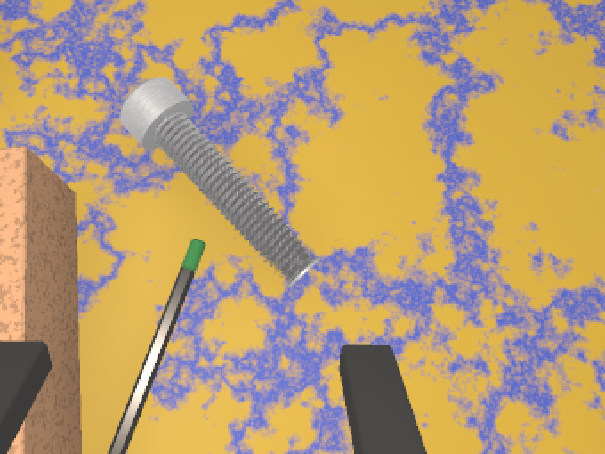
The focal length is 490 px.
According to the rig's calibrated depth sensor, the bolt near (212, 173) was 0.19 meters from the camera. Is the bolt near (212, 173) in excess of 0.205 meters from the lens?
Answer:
No
